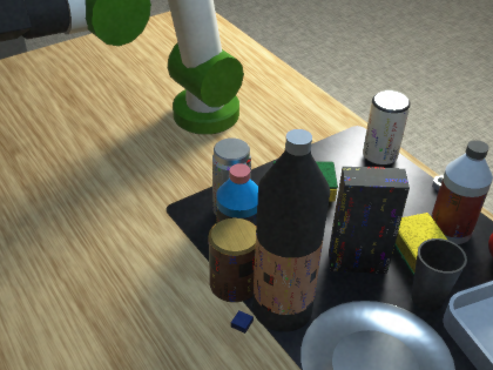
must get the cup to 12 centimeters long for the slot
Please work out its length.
It measures roughly 10.6 centimeters.

